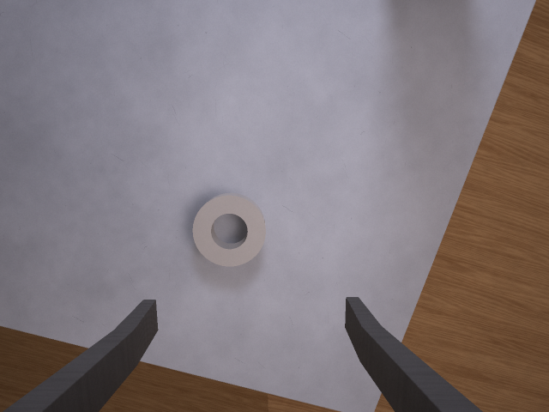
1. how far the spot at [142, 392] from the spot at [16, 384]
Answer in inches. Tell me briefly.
About 9.6 inches.
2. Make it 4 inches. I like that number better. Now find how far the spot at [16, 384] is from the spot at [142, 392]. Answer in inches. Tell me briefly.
About 9.6 inches.
